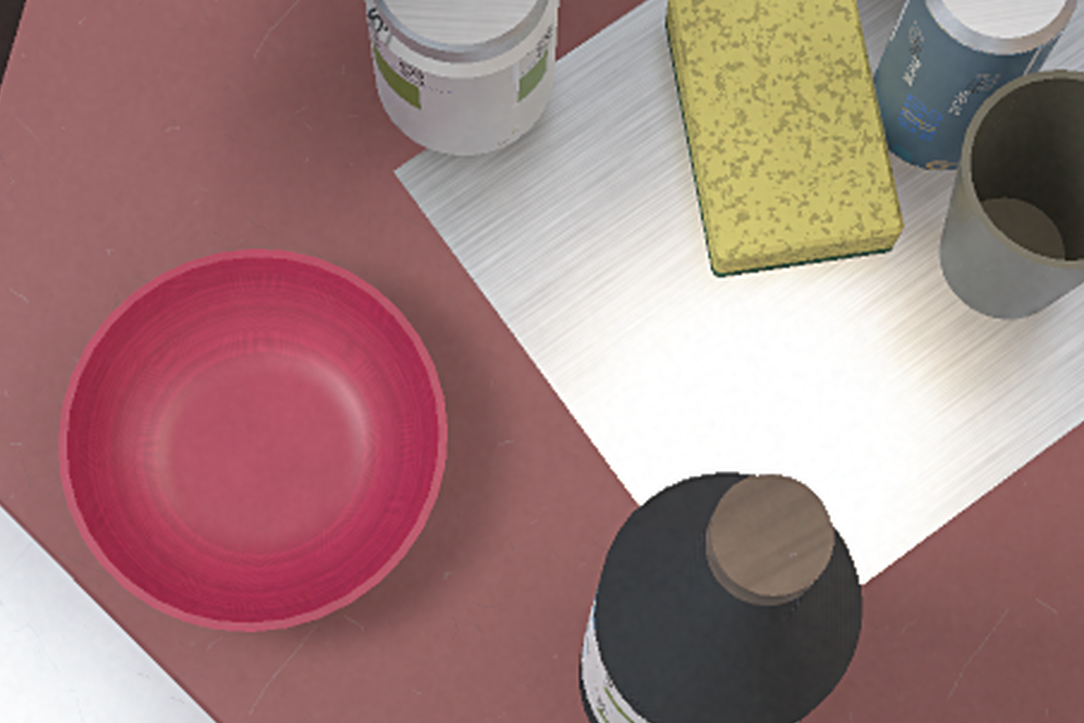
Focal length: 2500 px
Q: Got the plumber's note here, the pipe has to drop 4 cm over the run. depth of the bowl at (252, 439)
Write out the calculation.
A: Real size ≈ 13.7 cm
Edge pixels: (115, 577), (389, 303)
Apparent size = √((389 - 115)² + (577 - 303)²) = 387 px
Depth = focal length × real size / apparent size = 2500 × 13.7 / 387 = 88.5 cm
